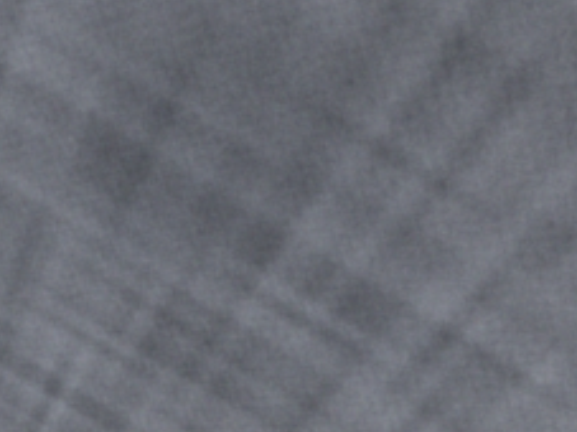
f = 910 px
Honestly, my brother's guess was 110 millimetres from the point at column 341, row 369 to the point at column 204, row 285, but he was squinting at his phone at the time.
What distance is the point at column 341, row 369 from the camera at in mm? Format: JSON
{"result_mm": 121}
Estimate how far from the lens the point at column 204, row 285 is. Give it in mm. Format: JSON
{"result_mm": 120}
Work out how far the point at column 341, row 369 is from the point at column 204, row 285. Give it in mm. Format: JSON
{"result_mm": 21}
